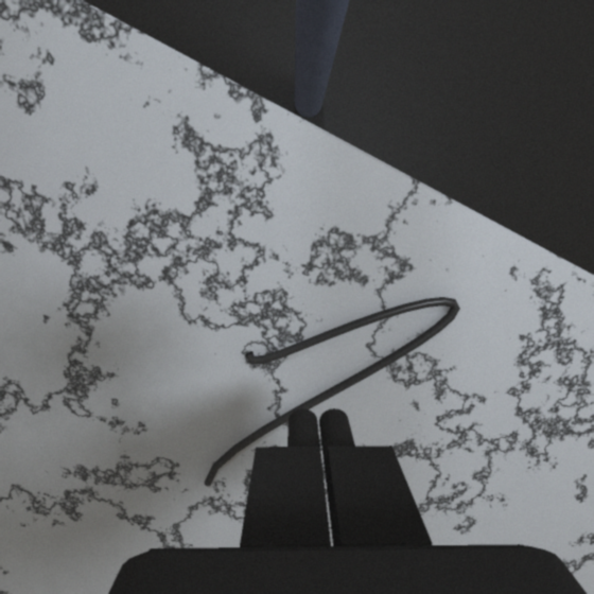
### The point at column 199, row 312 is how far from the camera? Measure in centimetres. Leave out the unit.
22.2

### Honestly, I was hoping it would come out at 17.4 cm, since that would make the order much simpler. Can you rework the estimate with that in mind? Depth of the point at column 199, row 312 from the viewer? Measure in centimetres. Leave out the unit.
22.2

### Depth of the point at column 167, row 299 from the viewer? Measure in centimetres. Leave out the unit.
22

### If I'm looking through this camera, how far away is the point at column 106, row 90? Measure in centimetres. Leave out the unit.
18.8

